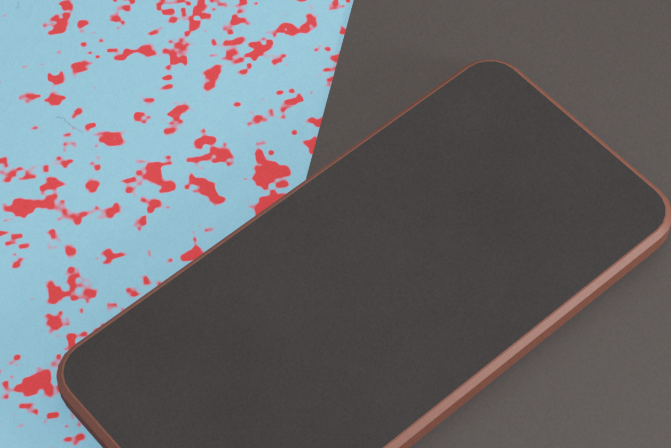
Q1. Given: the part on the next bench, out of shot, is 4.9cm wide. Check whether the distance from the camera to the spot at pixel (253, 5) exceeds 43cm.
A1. Yes

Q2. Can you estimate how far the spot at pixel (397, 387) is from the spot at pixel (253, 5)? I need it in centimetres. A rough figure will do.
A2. 14

